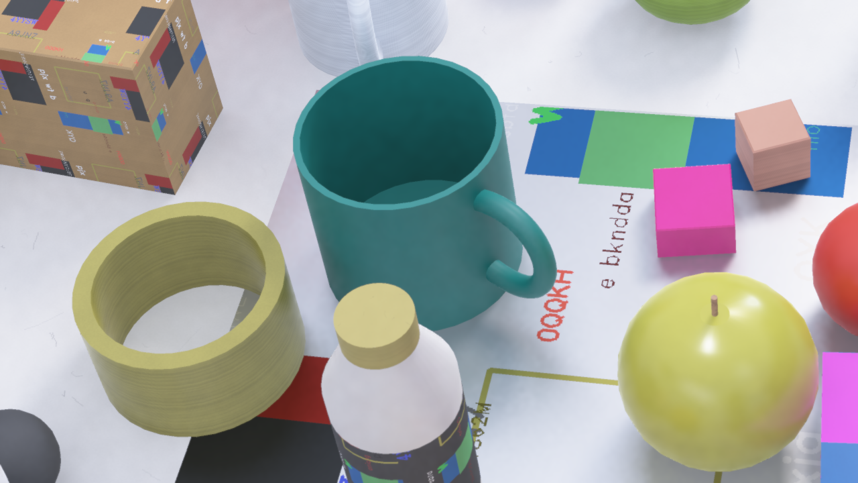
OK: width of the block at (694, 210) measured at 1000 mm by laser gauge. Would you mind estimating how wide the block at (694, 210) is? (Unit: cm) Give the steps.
1000 mm can't be right, so I'll go by the picture.
Distance ≈ 87.9 cm
Endpoints: (655, 213), (733, 208)
Size in pixels = √((733 - 655)² + (213 - 208)²) = 78 px
Focal length ≈ 2010 px
Real size = distance · size in pixels / focal length = 87.9 · 78 / 2010 = 3.4 cm
